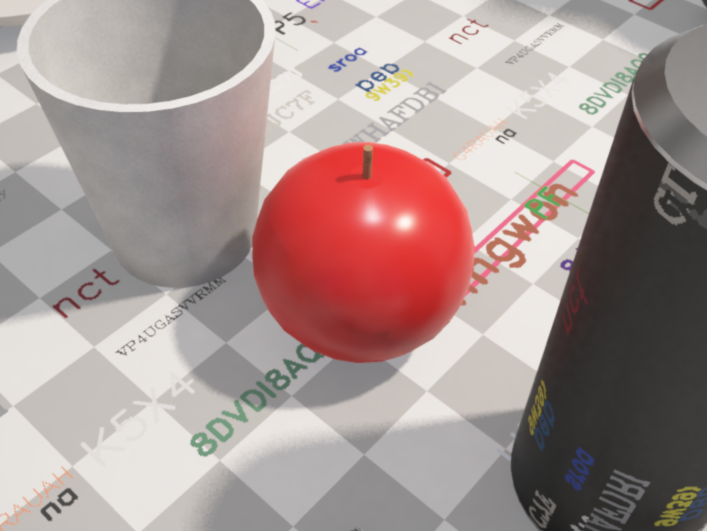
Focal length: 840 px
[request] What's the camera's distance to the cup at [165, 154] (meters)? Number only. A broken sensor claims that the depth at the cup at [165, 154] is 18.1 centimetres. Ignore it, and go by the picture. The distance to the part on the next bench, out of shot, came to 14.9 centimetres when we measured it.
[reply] 0.225
